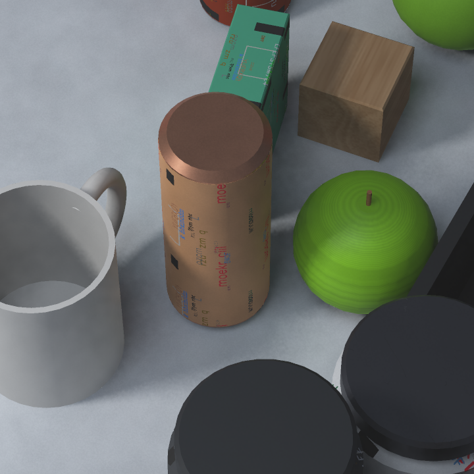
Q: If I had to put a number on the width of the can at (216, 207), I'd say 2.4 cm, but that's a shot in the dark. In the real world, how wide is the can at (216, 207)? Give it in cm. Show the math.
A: Distance: about 97.5 cm
Opposite edges: (162, 209), (270, 209)
Size in pixels = 270 - 162 = 108 px
Focal length: about 2040 px
Real size = distance * size in pixels / focal length = 97.5 * 108 / 2040 = 5.2 cm
